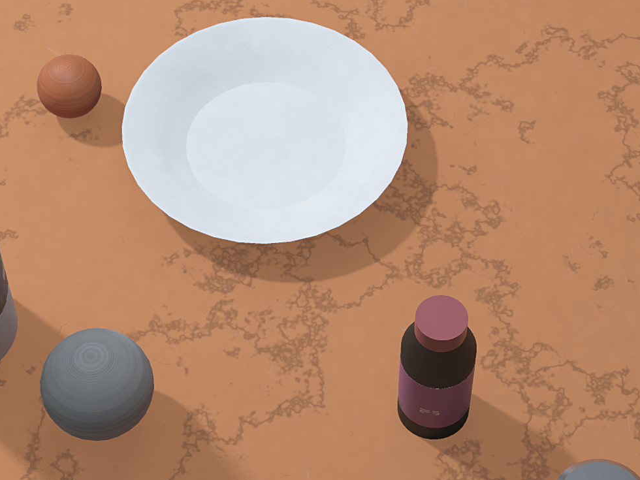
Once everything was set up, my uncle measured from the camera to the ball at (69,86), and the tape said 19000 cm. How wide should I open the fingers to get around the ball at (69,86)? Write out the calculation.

19000 cm can't be right, so I'll go by the picture.
Depth: about 121.2 cm
Opposite edges: (40, 71), (98, 100)
Size in pixels = sqrt((98 - 40)^2 + (100 - 71)^2) = 65 px
Focal length: about 1830 px
Actual size = depth * size in pixels / focal length = 121.2 * 65 / 1830 = 4.3 cm
